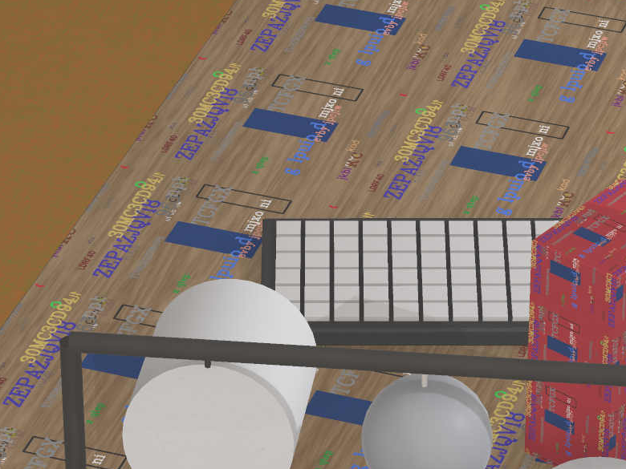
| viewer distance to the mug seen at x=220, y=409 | 2 m |
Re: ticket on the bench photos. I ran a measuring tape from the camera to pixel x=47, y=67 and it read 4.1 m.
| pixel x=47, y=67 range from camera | 4.1 m |
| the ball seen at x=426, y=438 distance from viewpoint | 2 m |
